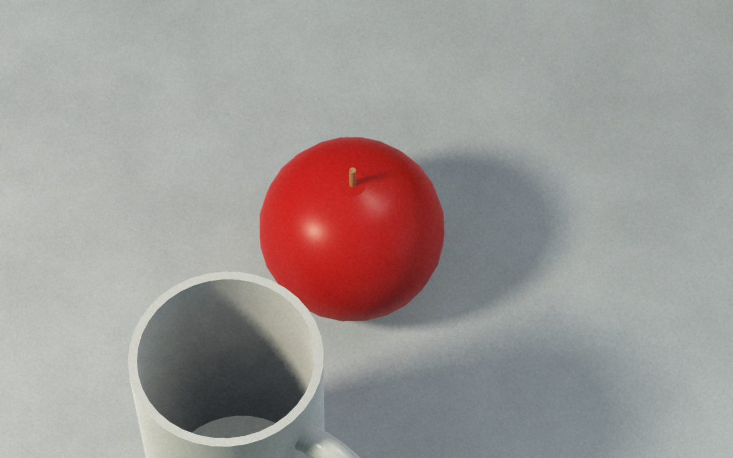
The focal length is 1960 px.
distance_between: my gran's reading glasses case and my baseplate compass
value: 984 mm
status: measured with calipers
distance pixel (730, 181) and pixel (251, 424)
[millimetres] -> About 231 mm.
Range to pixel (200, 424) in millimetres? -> About 764 mm.
